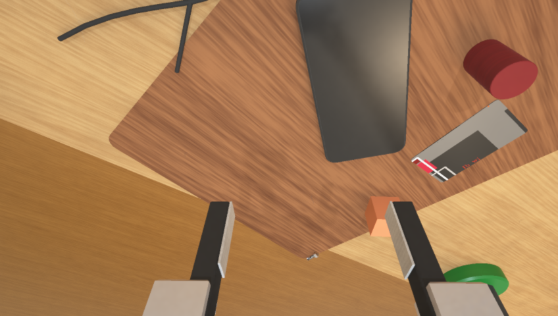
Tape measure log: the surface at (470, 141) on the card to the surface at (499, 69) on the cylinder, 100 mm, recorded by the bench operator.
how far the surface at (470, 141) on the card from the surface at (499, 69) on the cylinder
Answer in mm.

100 mm

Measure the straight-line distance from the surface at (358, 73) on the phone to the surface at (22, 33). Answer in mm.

about 250 mm

